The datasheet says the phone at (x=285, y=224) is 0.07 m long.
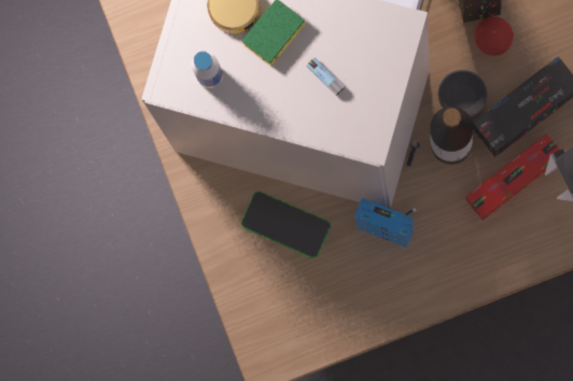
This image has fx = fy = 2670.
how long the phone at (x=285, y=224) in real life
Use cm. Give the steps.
Actual size = 7.0 cm (as stated)
Answer: 7.0 cm
